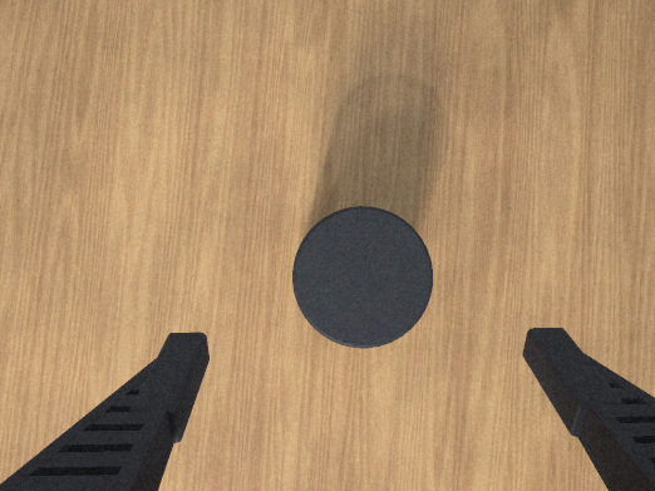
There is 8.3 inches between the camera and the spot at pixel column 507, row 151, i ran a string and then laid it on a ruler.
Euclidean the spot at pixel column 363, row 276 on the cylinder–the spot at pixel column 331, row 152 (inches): 2.9
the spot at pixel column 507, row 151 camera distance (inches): 8.3
